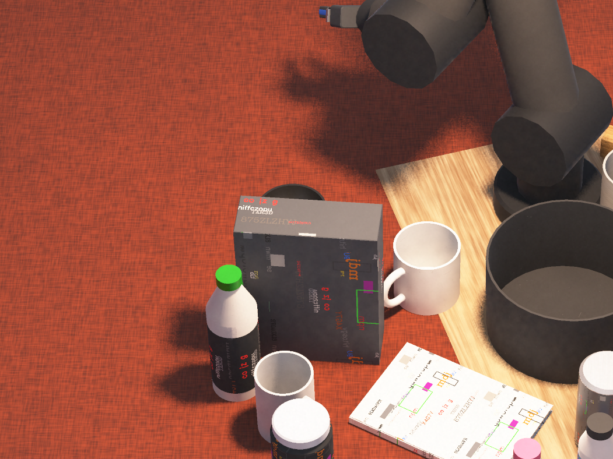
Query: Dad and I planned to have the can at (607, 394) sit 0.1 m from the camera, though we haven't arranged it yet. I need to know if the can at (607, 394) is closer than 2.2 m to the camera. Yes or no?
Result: No.
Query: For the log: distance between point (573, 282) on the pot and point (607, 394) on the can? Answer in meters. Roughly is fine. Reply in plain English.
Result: Around 0.3 m.
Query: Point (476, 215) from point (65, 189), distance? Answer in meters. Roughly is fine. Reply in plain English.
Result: ~0.5 m
